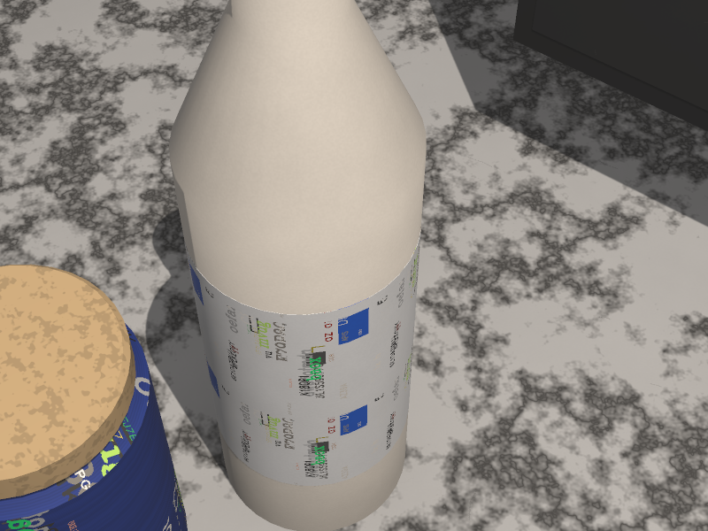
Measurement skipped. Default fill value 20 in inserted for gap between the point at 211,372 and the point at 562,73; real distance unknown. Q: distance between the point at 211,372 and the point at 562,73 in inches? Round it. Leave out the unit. 12
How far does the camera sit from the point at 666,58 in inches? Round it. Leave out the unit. 19
